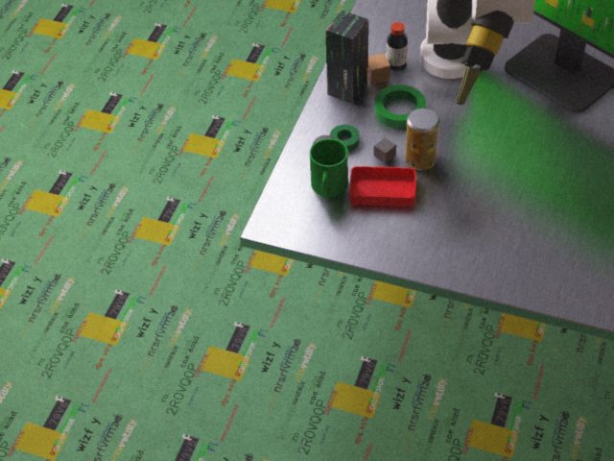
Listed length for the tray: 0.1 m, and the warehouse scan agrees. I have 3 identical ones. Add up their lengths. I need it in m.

0.3

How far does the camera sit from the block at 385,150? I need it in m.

1.74

